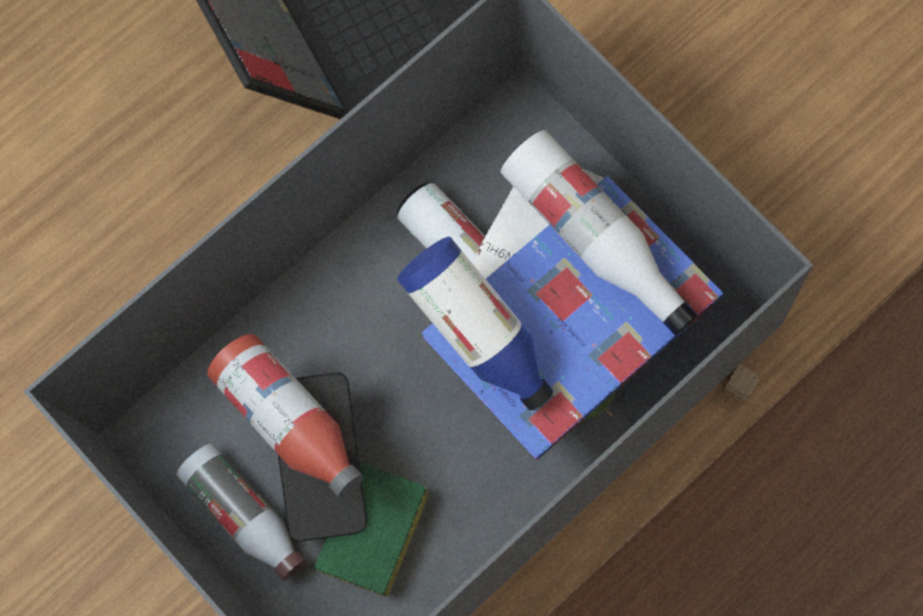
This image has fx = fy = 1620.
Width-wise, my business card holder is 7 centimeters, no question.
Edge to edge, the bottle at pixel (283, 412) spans 6 centimeters.
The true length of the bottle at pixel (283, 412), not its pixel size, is 18 centimeters.
